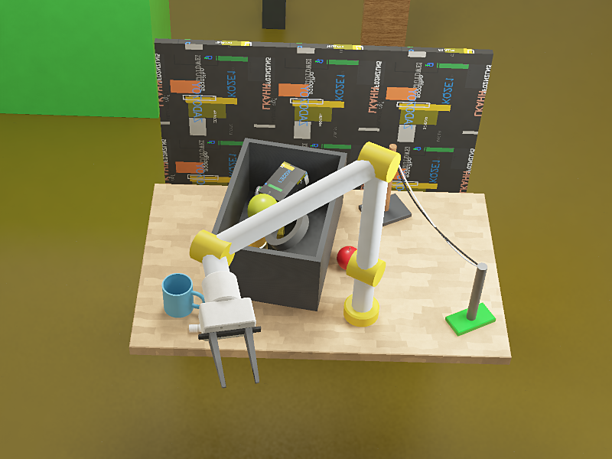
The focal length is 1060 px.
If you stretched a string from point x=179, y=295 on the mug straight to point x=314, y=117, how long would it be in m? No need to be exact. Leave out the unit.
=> 0.8
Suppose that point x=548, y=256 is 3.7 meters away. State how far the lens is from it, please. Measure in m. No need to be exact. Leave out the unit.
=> 3.7
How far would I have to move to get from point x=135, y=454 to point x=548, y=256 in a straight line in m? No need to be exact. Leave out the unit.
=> 1.6
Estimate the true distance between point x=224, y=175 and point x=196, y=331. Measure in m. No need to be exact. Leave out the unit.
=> 0.8
